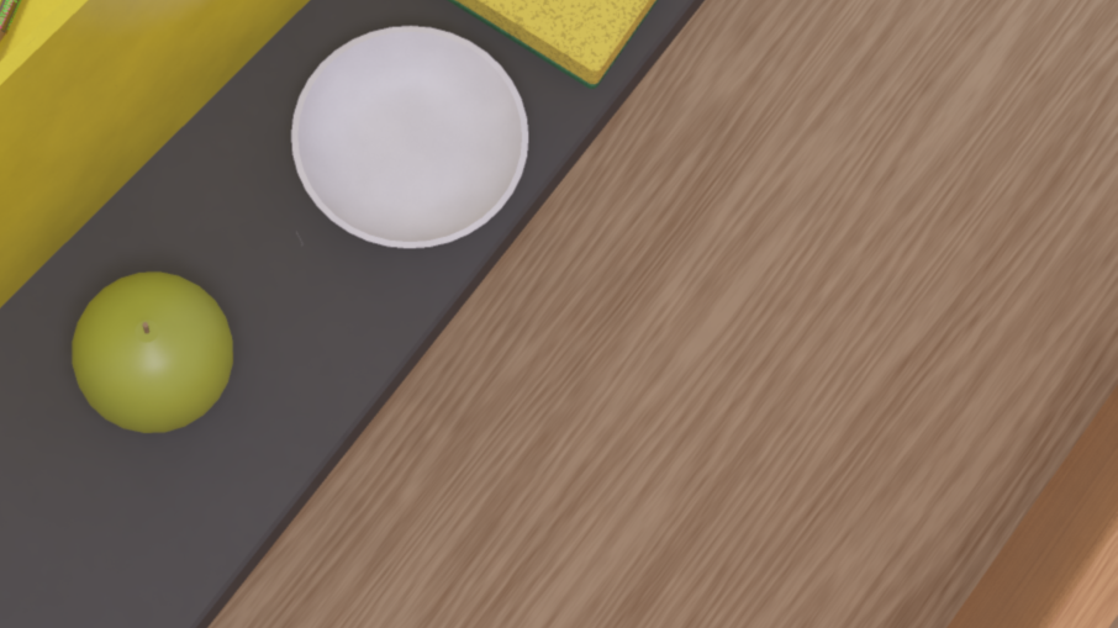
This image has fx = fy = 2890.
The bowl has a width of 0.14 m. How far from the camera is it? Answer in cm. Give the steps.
True size = 14.0 cm (given)
Edge pixels: (306, 85), (514, 189)
Size in the image = √((514 - 306)² + (189 - 85)²) = 233 px
Depth = focal length · true size / size in the image = 2890 · 14.0 / 233 = 173.6 cm
